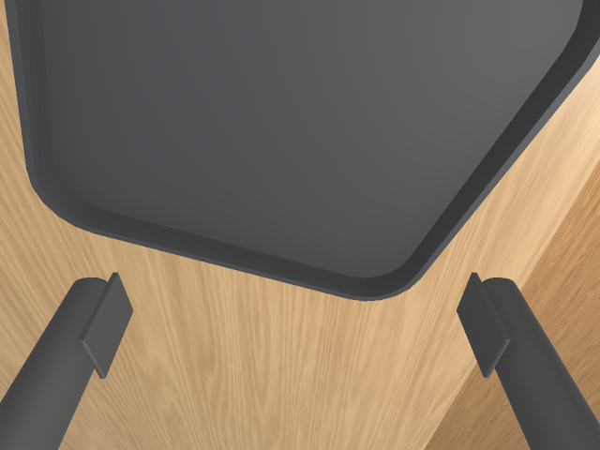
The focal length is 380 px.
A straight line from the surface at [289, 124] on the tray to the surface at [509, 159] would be 4 in long.
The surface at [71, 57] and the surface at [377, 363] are 11.3 in apart.
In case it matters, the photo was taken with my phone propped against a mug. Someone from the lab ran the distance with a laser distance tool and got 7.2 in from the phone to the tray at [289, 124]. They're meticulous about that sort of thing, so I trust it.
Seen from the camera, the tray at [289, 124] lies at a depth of 7.2 in.
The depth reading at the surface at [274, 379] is 13.3 in.
